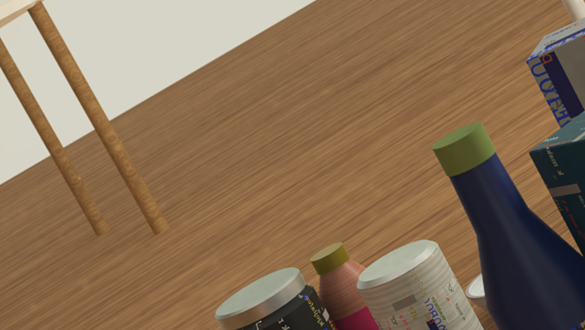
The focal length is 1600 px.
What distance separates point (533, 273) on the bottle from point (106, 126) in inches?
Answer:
73
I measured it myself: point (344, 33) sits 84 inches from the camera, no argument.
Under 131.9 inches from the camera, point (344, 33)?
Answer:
yes
